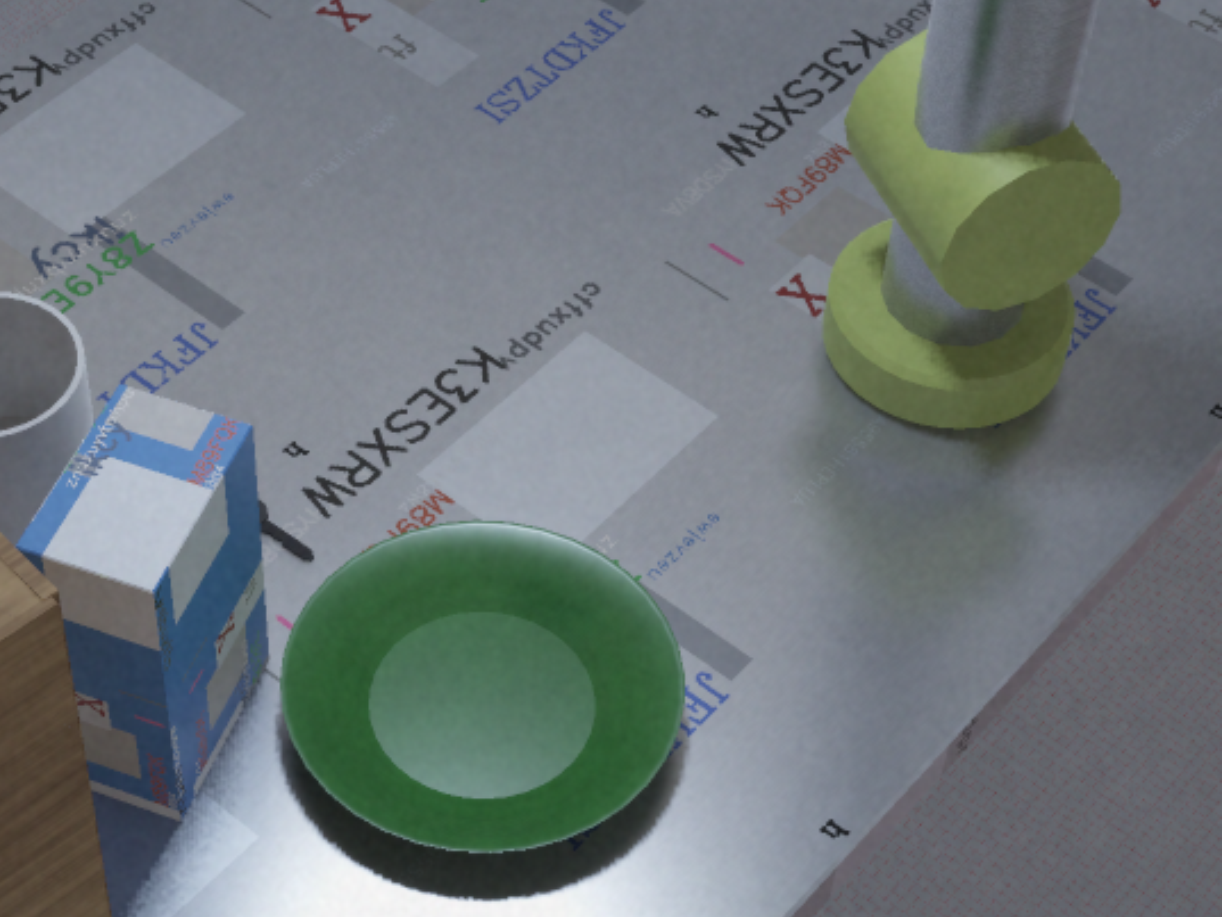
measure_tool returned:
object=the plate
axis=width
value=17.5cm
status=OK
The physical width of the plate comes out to 17.5cm.
